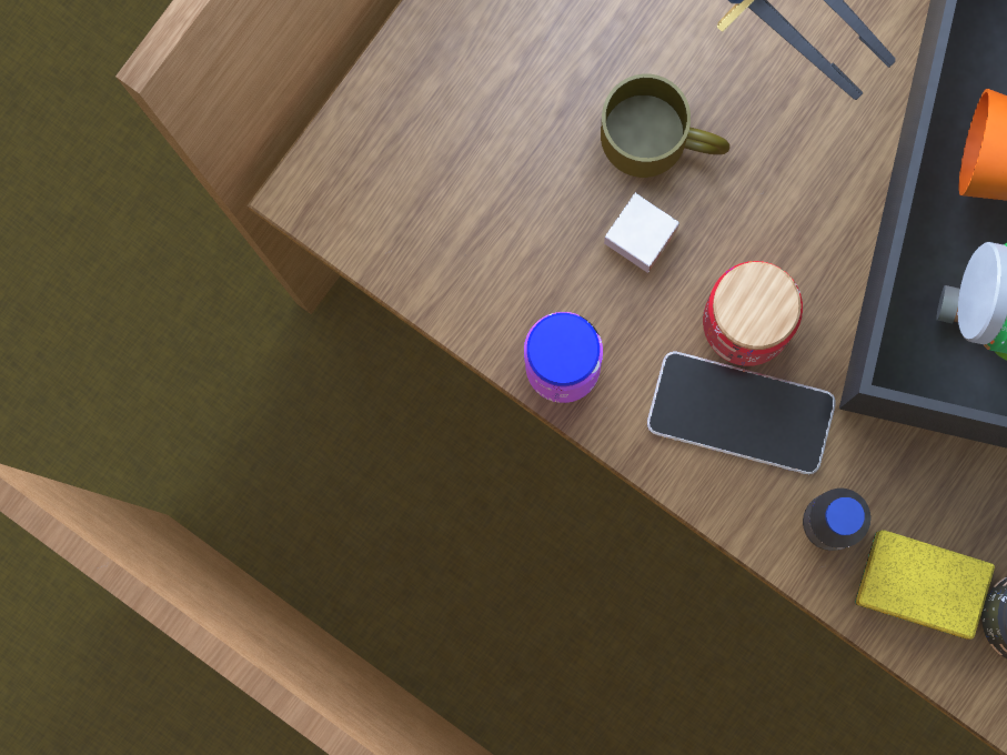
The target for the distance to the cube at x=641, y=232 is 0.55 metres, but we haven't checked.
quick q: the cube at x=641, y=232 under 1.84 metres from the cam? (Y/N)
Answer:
N
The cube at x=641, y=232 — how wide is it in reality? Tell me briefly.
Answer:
The width across the cube at x=641, y=232 works out to 0.05 metres.
